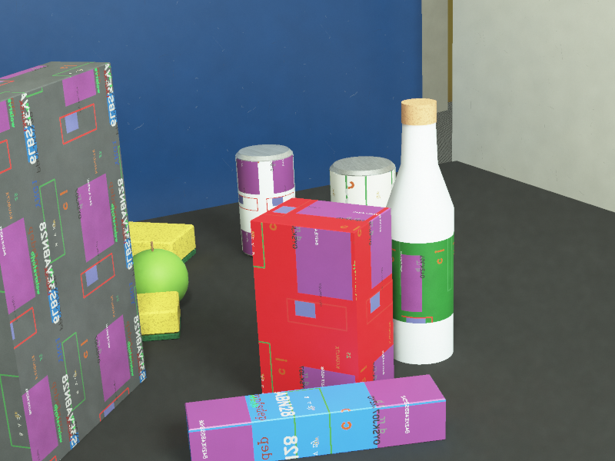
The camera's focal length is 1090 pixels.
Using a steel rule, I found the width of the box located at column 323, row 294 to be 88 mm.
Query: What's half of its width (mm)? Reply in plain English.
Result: That comes to 44 mm.
